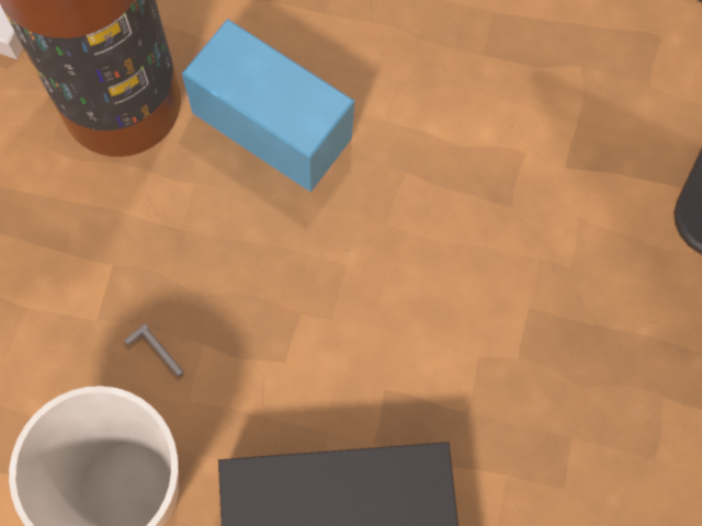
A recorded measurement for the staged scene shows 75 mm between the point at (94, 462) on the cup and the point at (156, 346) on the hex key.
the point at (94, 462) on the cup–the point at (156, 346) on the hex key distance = 75 mm.
